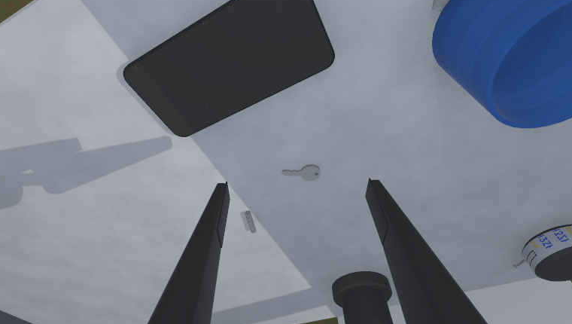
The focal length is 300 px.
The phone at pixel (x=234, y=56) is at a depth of 227 millimeters.
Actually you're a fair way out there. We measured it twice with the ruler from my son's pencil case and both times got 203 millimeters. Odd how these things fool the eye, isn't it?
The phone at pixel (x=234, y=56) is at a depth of 203 millimeters.
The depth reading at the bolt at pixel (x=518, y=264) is 396 millimeters.
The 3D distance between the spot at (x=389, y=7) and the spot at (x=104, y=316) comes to 584 millimeters.
